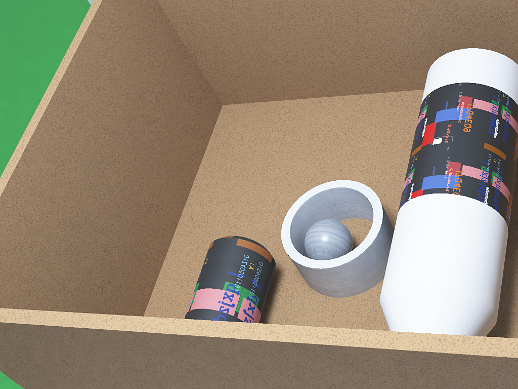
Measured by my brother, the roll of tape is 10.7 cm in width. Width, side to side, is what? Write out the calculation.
Real size = 10.7 cm, as given
So the width is 10.7 cm.
